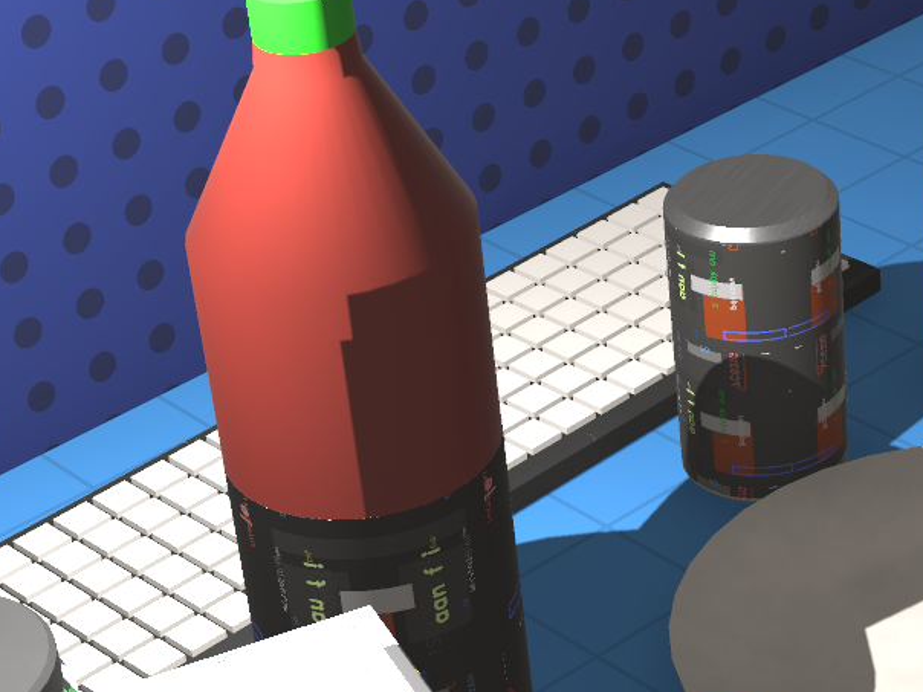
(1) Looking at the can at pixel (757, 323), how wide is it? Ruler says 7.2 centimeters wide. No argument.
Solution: 7.2 centimeters
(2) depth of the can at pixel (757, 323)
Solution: 128.5 centimeters
